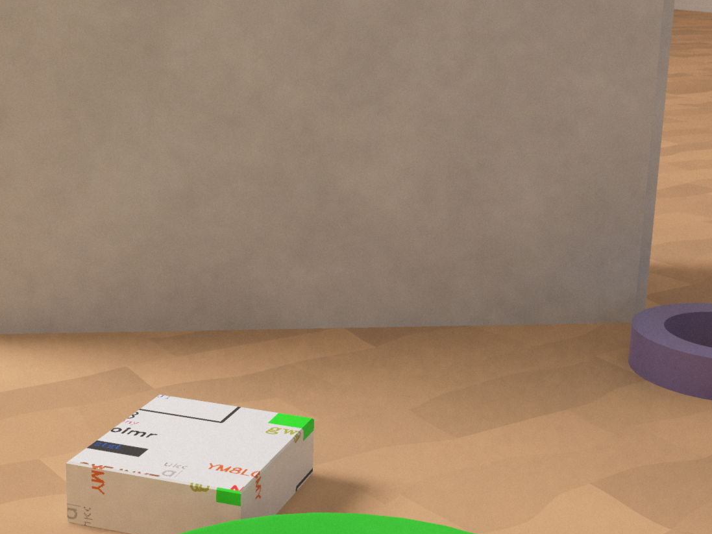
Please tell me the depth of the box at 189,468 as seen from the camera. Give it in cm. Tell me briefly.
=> Approximately 52.1 centimeters.
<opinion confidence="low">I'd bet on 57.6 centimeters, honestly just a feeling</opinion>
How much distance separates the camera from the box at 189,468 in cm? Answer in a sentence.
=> It's about 52.1 centimeters away.
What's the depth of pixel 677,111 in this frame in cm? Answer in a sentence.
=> It's about 185.2 centimeters away.
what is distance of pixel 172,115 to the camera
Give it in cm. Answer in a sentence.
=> I'd say 75 centimeters.
